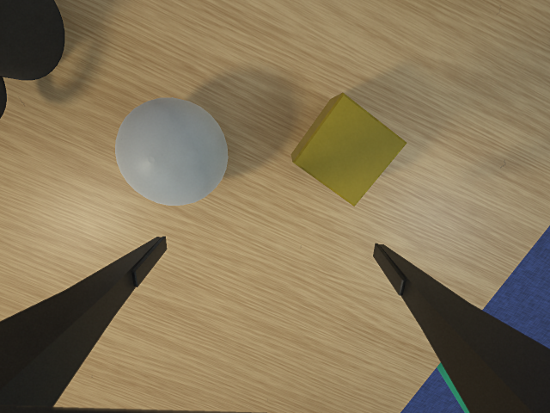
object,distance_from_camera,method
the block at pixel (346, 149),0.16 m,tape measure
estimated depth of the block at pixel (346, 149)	0.16 m
